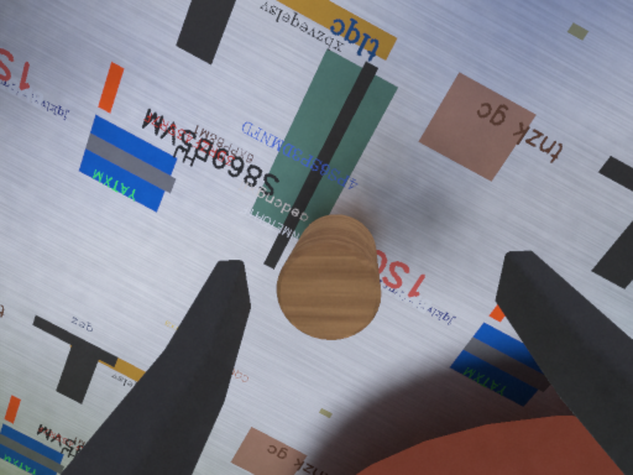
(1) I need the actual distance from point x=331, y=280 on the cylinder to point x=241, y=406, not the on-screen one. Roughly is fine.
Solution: 4 in
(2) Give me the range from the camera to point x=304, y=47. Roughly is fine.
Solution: 5 in
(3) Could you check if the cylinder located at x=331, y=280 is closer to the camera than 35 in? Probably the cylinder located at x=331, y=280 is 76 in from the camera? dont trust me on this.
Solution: yes
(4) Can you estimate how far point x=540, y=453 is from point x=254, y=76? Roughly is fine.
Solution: 6 in
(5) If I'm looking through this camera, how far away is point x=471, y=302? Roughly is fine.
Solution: 5 in
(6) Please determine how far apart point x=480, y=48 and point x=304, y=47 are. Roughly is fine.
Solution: 2 in
